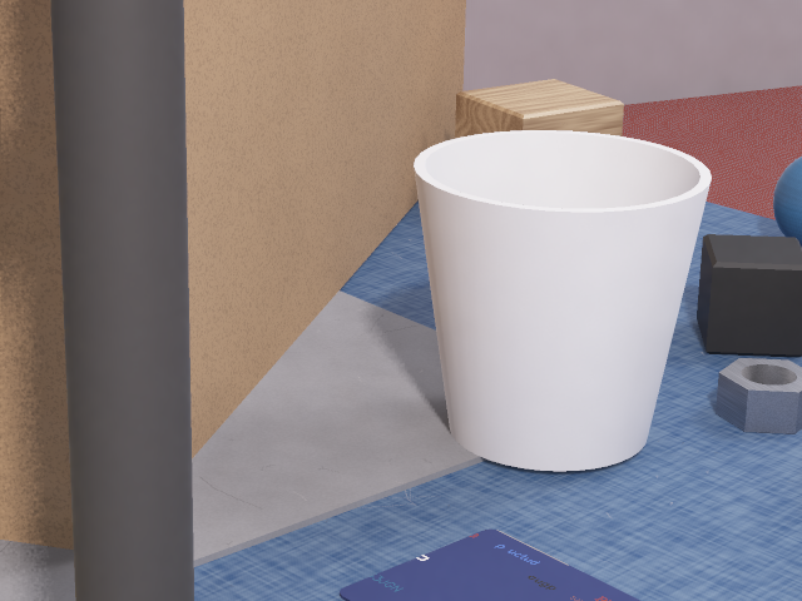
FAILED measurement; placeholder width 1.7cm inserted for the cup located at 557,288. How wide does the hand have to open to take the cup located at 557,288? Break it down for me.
Depth: about 52.2 cm
Opposite edges: (432, 300), (681, 300)
Size in pixels = 681 - 432 = 249 px
Focal length: about 1890 px
True size = depth * size in pixels / focal length = 52.2 * 249 / 1890 = 6.9 cm
